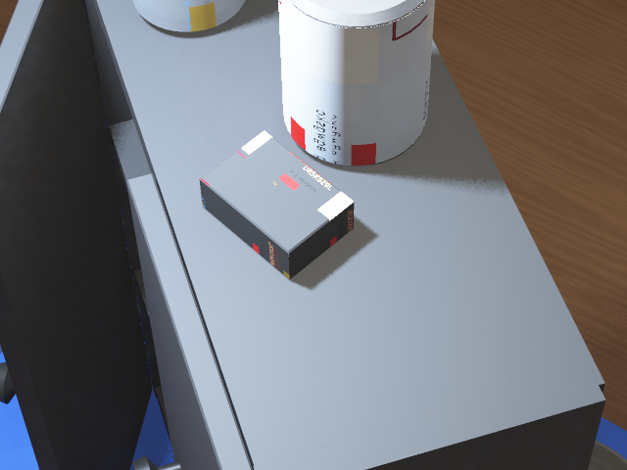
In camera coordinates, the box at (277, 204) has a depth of 787mm.
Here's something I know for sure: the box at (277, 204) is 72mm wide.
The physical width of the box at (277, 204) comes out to 72mm.
